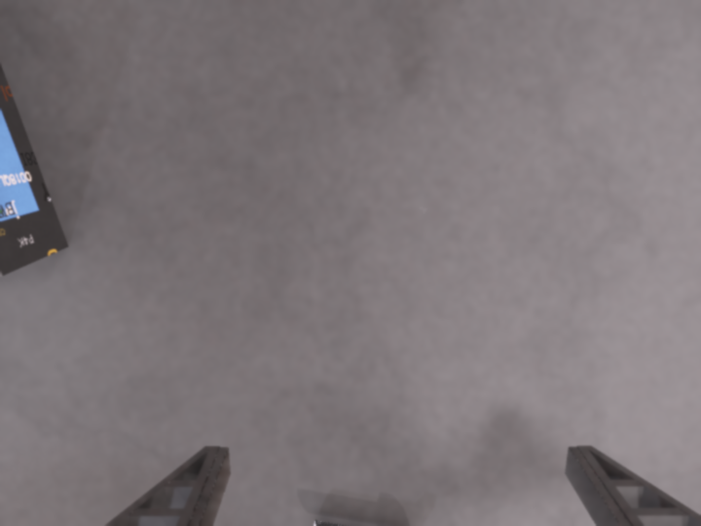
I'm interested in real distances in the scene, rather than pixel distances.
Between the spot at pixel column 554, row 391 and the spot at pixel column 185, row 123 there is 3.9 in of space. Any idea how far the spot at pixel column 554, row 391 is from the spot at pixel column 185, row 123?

3.9 in.

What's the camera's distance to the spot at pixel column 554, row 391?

4.6 in.

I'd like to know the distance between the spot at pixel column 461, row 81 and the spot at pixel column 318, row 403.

3 in.

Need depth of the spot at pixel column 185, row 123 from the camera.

4 in.

